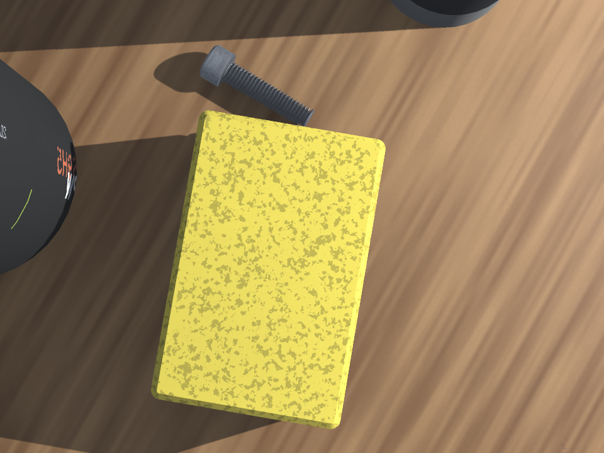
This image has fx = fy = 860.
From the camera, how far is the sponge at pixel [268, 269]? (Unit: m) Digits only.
0.256
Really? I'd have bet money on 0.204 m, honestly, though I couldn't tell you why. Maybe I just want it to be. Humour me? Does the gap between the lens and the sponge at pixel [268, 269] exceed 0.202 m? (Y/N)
Y
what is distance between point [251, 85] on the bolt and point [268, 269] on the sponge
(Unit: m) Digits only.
0.069
